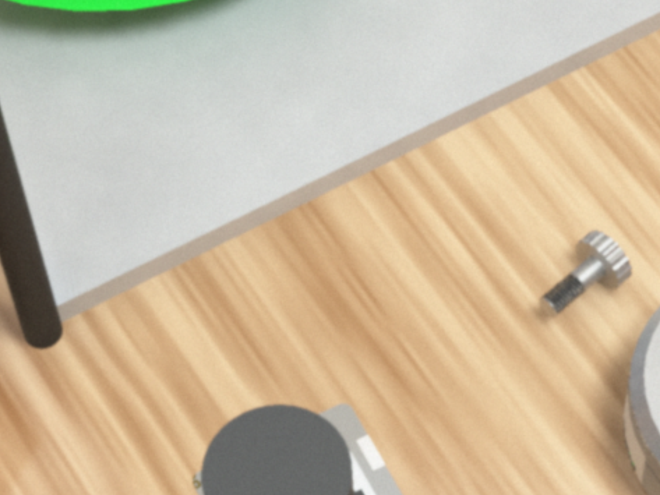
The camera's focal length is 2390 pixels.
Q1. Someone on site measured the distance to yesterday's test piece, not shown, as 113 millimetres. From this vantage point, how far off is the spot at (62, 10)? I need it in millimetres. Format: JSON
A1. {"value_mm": 806}

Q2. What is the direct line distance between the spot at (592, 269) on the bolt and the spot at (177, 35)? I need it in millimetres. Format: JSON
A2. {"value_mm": 163}

